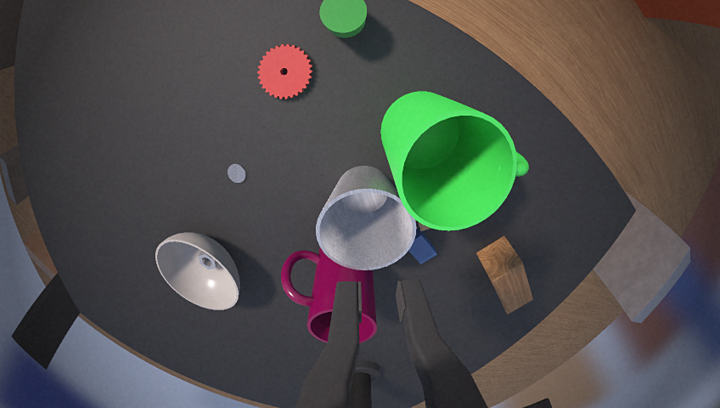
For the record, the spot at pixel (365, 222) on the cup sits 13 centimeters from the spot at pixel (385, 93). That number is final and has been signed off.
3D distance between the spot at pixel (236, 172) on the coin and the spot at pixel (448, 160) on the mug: 22 centimeters
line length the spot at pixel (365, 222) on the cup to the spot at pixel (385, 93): 13 centimeters
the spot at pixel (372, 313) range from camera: 22 centimeters
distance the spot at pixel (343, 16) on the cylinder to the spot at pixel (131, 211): 38 centimeters
